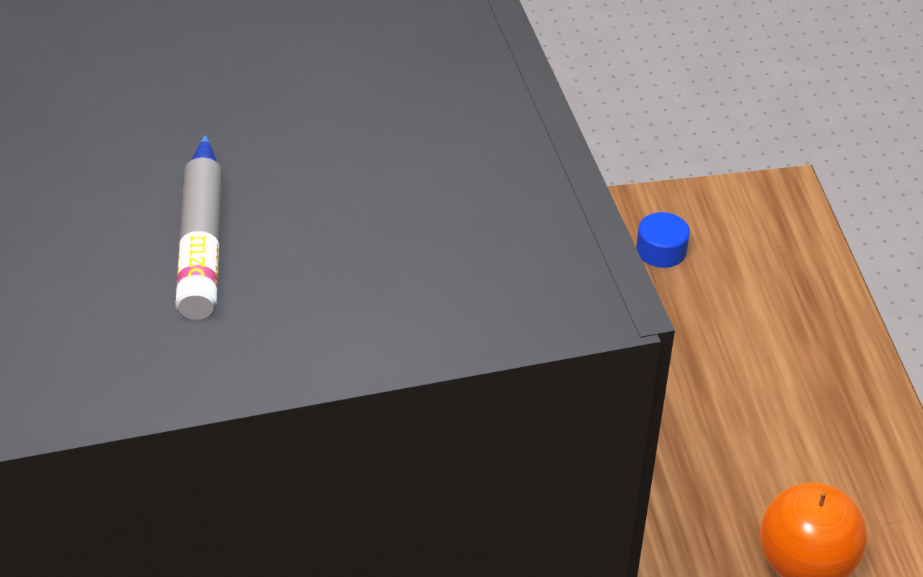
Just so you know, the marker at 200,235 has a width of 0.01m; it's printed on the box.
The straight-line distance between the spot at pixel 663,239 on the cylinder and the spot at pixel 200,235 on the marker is 0.502m.
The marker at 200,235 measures 0.01m across.
